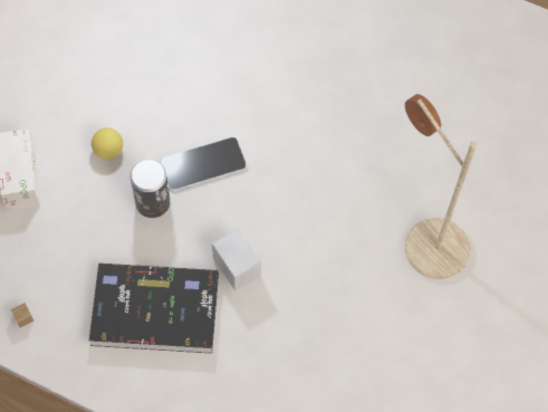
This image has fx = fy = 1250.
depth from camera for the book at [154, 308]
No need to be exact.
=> ~2.2 m.
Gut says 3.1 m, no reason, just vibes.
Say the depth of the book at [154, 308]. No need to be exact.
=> ~2.2 m.
